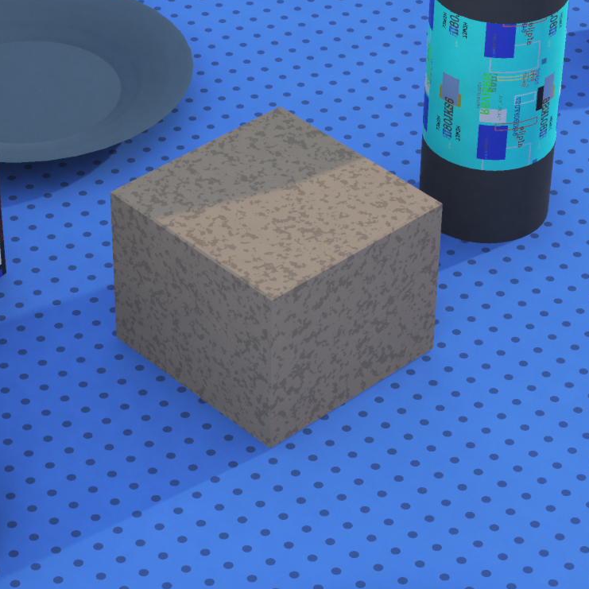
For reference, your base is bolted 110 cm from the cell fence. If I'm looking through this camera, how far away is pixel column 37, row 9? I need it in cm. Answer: Pixel column 37, row 9 sits 116.6 cm from the camera.
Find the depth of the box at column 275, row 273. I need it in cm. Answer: In camera coordinates, the box at column 275, row 273 has a depth of 88.8 cm.
